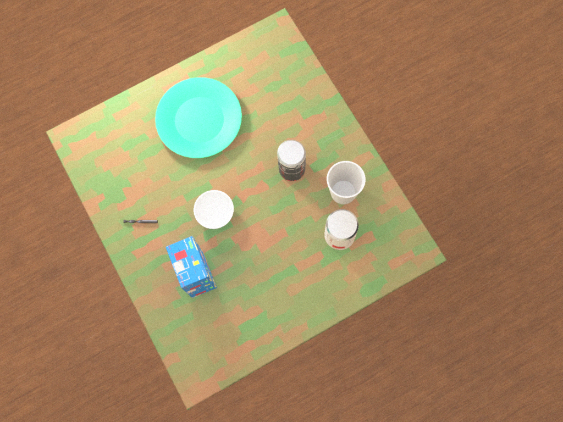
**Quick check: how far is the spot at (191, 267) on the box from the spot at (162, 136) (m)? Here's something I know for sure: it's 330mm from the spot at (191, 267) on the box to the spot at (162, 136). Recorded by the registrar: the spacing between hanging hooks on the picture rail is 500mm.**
0.33 m.

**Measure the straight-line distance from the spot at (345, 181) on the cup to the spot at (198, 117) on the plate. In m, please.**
0.34 m.

